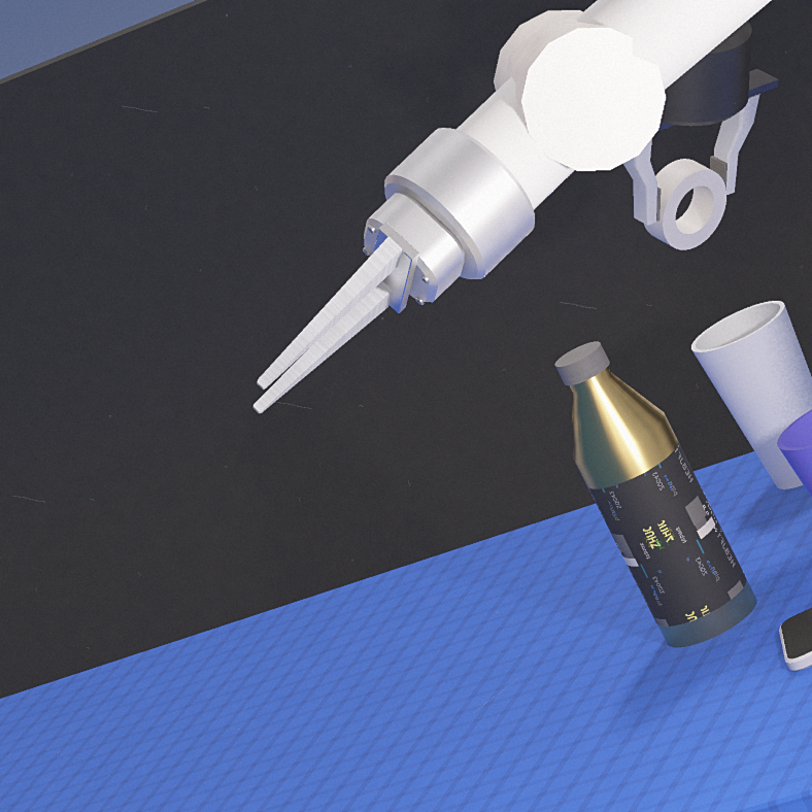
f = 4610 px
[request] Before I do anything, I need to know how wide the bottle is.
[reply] 0.06 m
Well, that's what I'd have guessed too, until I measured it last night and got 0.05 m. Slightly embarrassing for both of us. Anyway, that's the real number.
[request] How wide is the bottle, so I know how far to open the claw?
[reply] 0.05 m
